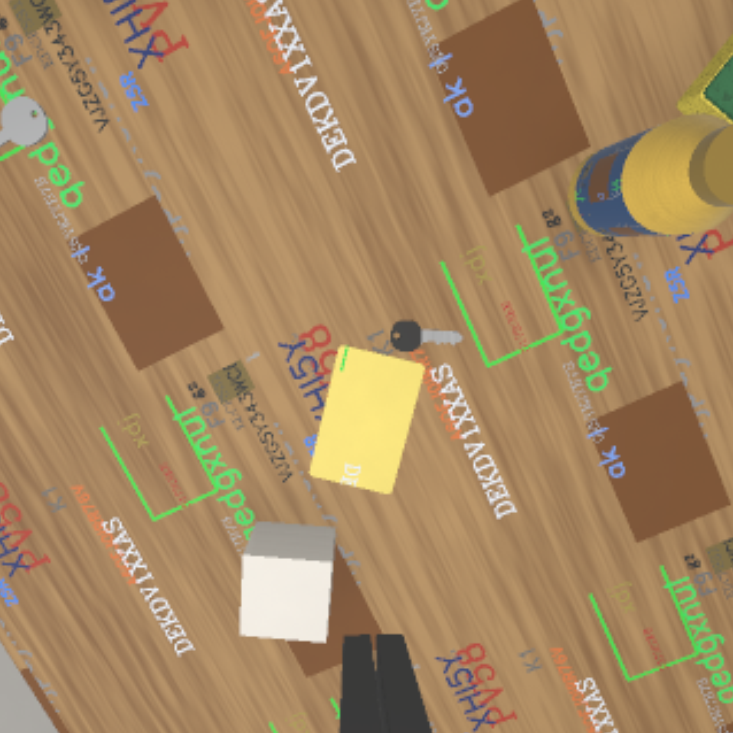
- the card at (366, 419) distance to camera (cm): 43.8
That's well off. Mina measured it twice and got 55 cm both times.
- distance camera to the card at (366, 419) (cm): 55
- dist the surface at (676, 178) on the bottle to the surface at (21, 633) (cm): 59.5
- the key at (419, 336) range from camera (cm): 53.6
